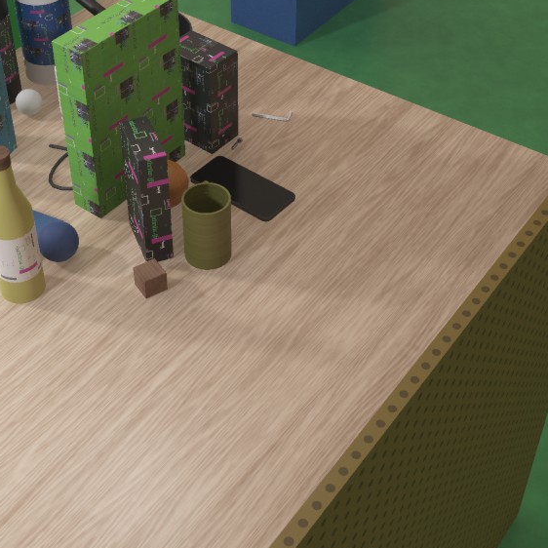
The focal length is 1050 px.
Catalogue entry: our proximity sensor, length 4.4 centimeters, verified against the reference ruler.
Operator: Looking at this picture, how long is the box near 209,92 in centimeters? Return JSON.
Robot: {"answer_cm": 18}
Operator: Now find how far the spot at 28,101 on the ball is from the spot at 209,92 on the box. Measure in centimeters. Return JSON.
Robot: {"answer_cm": 32}
